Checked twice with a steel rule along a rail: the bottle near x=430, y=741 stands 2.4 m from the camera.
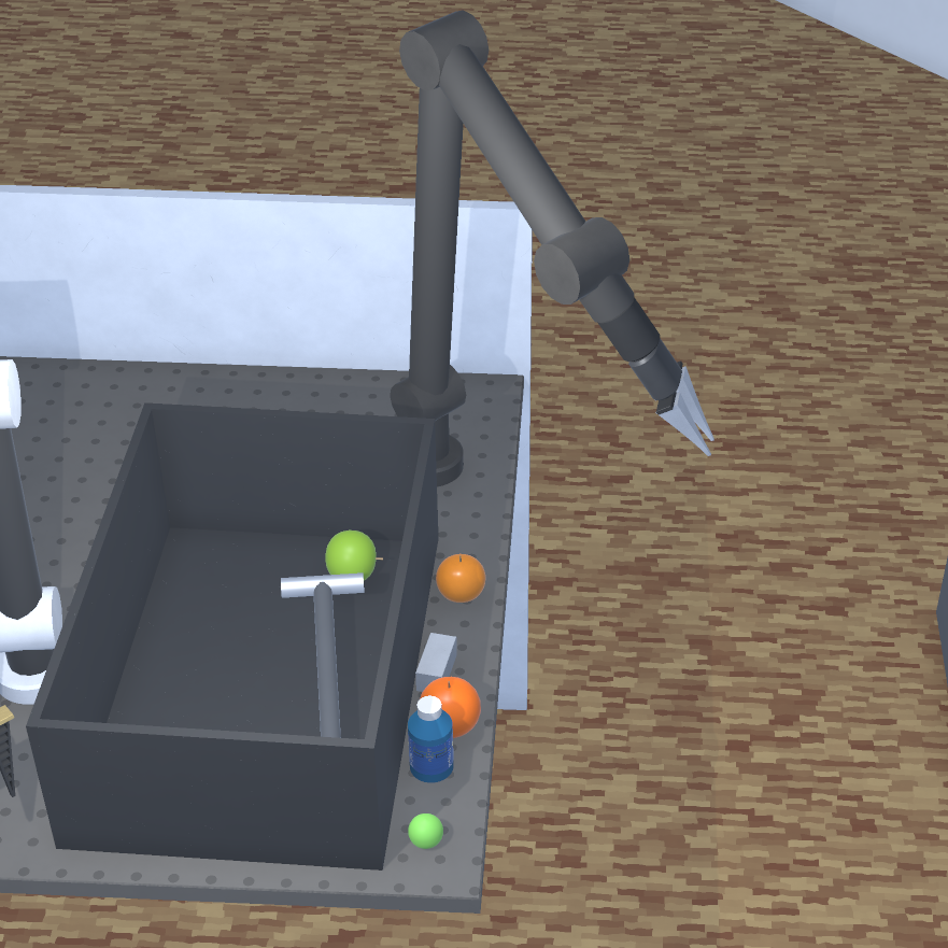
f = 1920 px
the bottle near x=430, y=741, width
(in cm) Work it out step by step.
Distance ≈ 240.0 cm (your figure)
Edges: (408, 740), (452, 739)
Size in the image = √((452 - 408)² + (740 - 739)²) = 44 px
Real size = distance · size in the image / focal length = 240.0 · 44 / 1920 = 5.5 cm
